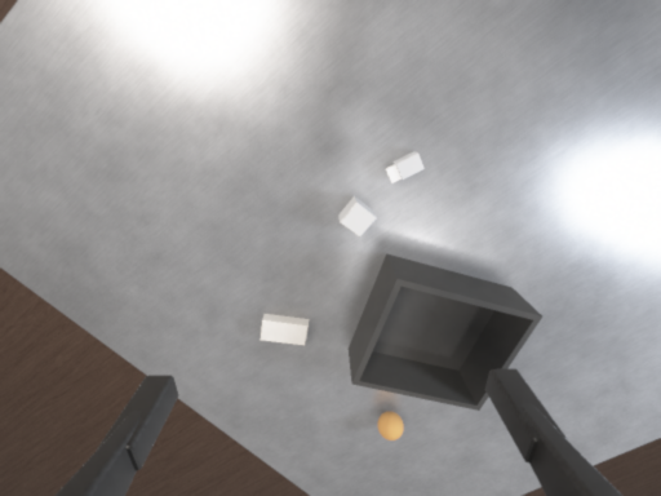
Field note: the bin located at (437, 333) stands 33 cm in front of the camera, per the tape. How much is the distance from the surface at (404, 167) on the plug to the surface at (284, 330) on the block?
18.7 cm.
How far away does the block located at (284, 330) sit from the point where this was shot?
31.1 cm.
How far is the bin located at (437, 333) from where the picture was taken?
33 cm.
